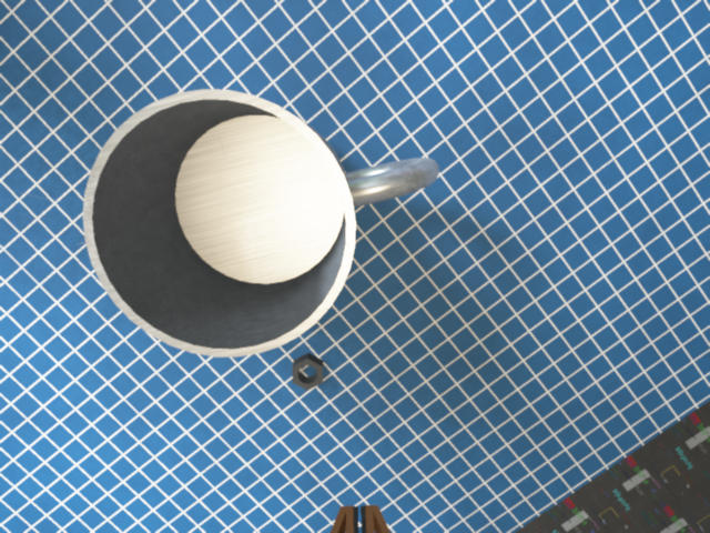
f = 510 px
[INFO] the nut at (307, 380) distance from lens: 279 millimeters
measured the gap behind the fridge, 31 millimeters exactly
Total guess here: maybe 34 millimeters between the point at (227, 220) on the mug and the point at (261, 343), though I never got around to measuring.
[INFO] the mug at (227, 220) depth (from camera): 258 millimeters
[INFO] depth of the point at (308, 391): 285 millimeters
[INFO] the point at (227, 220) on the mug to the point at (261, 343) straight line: 97 millimeters
